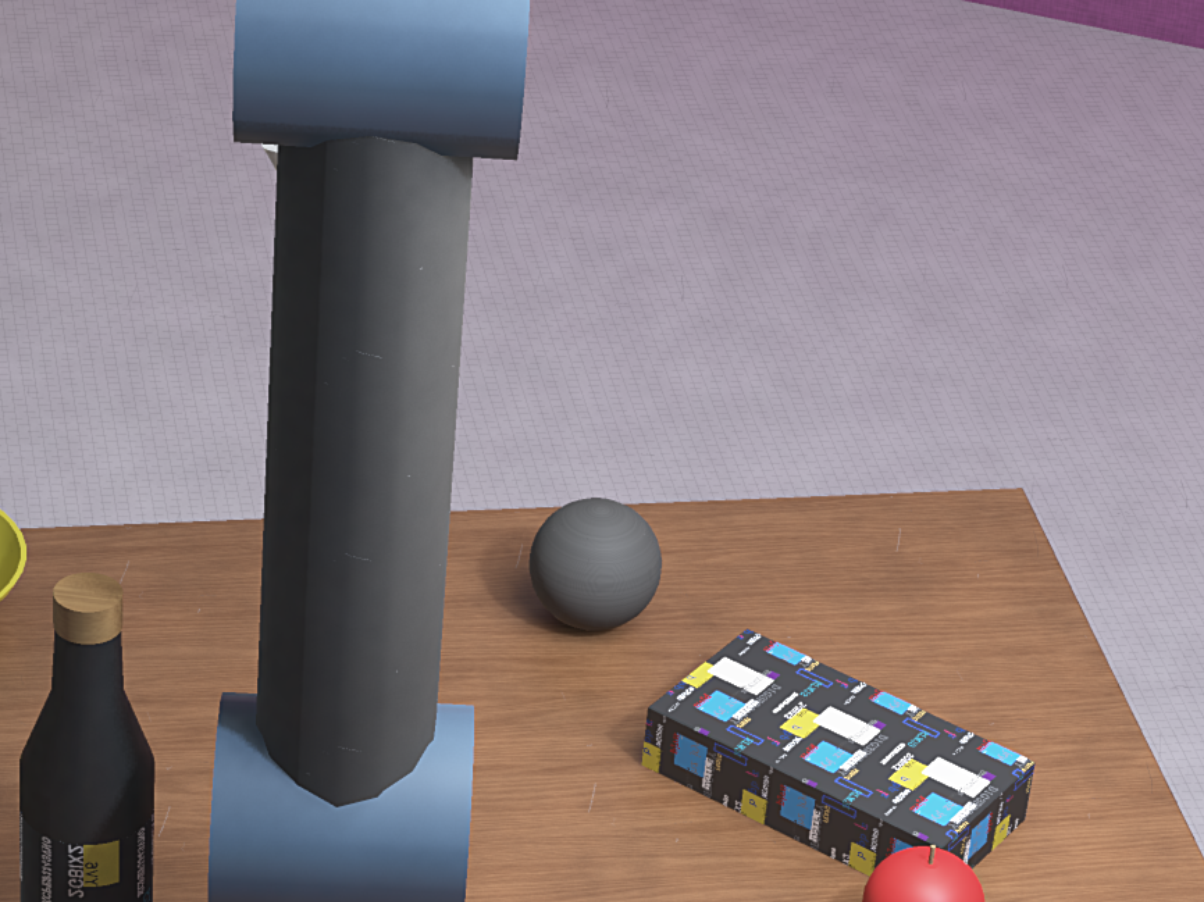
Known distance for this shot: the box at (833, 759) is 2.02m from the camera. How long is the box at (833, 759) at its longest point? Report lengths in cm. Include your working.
Distance from the camera = 202.0 cm, as given
Edge pixels: (672, 689), (1001, 842)
Size in the image = √((1001 - 672)² + (842 - 689)²) = 363 px
Focal length ≈ 4000 px
True size = distance from the camera × size in the image / focal length = 202.0 × 363 / 4000 = 18.3 cm
